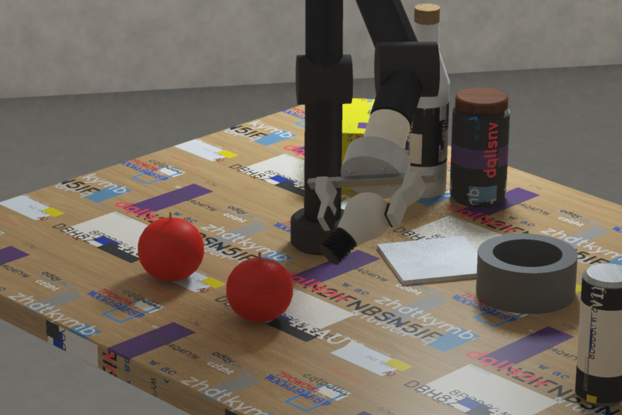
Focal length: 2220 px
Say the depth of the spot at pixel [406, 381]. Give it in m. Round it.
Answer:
Approximately 2.2 m.
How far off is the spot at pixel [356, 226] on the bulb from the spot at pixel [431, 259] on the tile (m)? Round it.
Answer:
Approximately 0.4 m.
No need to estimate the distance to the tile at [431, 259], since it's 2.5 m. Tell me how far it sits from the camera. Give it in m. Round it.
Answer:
2.5 m.
